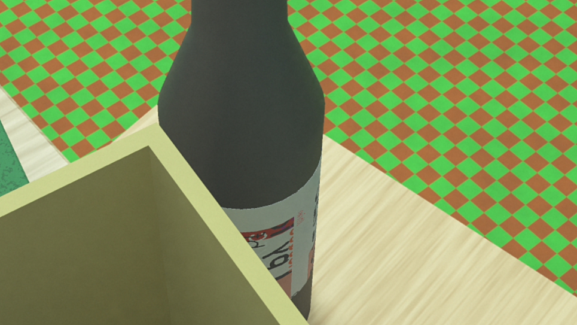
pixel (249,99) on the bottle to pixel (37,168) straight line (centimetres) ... 22
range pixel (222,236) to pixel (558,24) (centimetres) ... 138
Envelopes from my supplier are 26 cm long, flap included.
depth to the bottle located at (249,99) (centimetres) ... 36
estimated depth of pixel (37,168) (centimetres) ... 55
